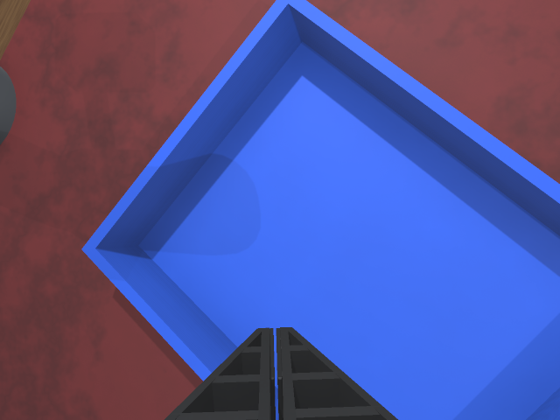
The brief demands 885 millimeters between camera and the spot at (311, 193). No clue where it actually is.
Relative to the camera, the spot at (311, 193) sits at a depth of 274 millimeters.
